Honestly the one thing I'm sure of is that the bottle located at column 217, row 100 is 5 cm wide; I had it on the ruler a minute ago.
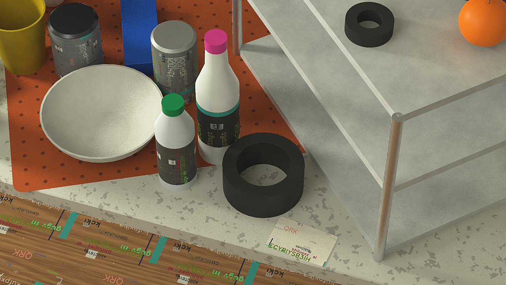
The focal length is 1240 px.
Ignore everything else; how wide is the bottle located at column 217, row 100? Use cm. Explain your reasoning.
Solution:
Real size ≈ 5.0 cm (as stated)
No estimate is needed, so the answer is 5.0 cm.
